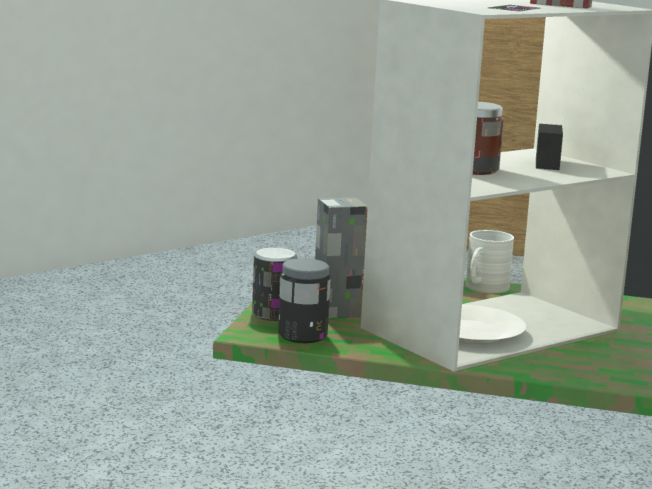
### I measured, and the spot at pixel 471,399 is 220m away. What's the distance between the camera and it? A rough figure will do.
220m can't be right. It looks like about 3.7m.

